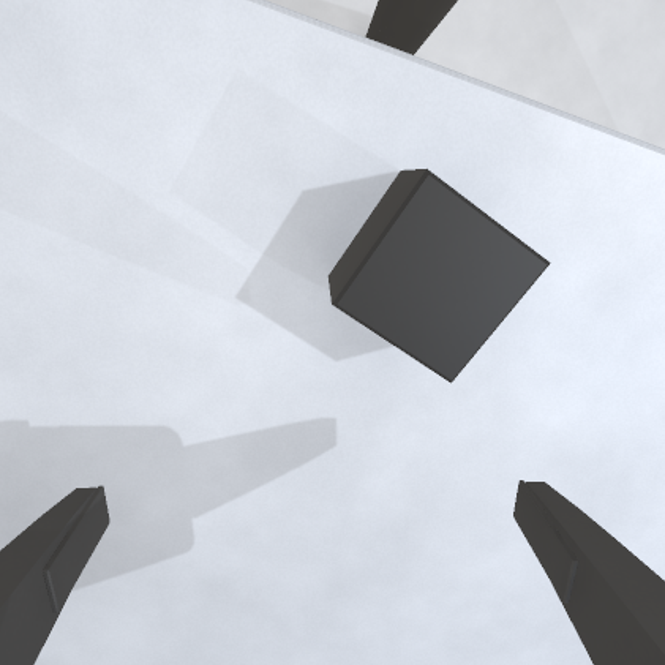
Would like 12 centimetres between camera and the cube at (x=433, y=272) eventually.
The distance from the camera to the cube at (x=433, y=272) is 11.2 centimetres.
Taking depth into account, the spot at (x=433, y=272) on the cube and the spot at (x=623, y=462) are 11.6 centimetres apart.
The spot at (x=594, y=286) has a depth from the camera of 15.2 centimetres.
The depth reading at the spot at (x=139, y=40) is 12.8 centimetres.
